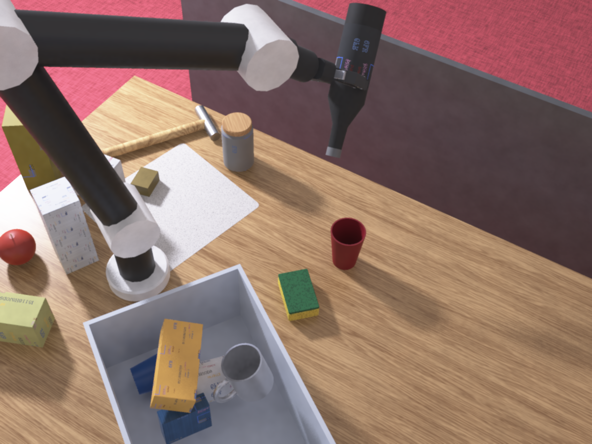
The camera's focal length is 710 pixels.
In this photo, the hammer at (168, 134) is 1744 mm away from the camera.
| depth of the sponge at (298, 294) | 1452 mm |
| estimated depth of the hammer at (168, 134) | 1744 mm |
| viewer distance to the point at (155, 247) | 1512 mm |
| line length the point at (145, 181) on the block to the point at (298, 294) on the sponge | 466 mm |
